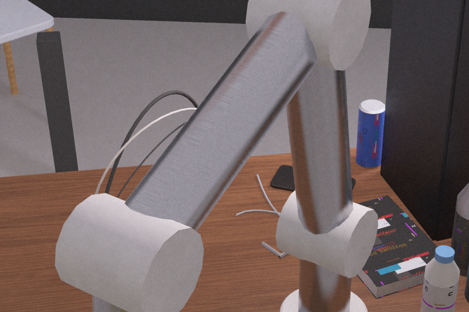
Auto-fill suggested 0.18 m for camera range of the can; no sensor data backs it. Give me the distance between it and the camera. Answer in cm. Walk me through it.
Real size ≈ 5.0 cm
Edges: (357, 133), (382, 134)
Size in the image = √((382 - 357)² + (134 - 133)²) = 25 px
Focal length ≈ 960 px
Depth = focal length · real size / size in the image = 960 · 5.0 / 25 = 192.0 cm
